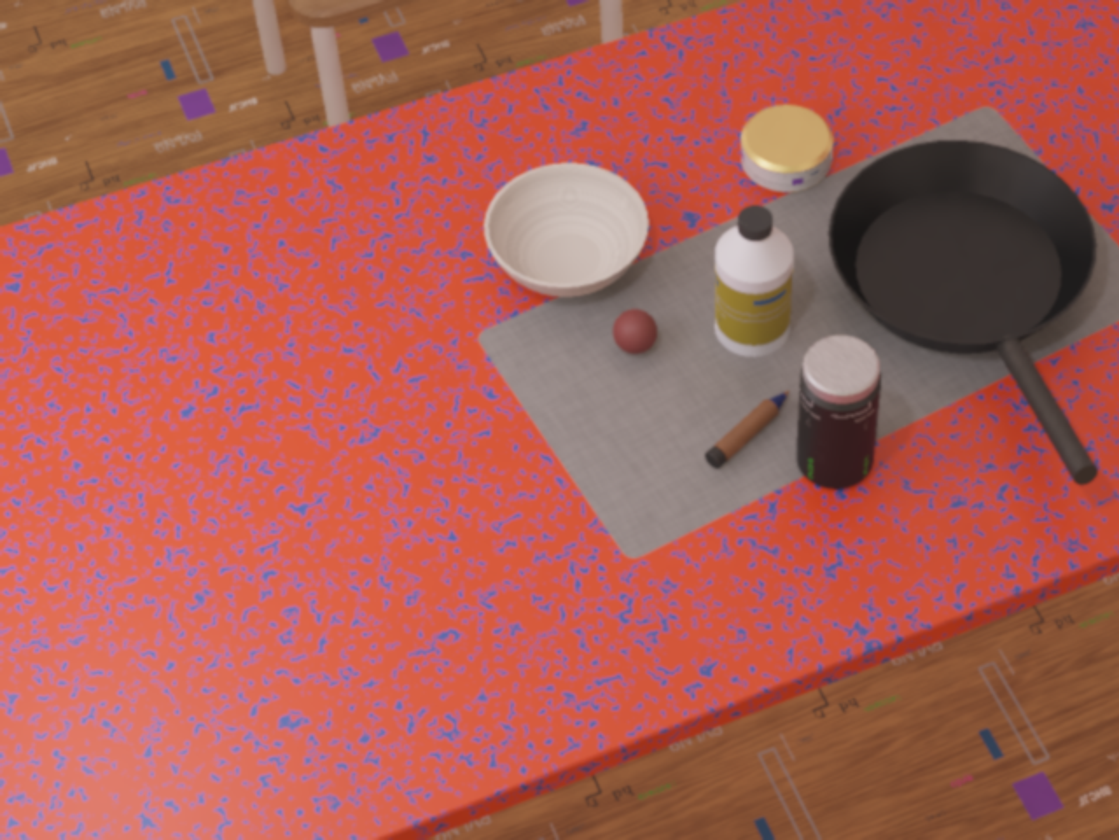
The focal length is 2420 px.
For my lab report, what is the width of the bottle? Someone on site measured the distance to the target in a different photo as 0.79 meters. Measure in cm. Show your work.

Distance from the camera ~ 207.0 cm
Endpoints: (715, 280), (791, 280)
Apparent span = 791 - 715 = 76 px
Physical span = distance from the camera * apparent span / focal length = 207.0 * 76 / 2420 = 6.5 cm
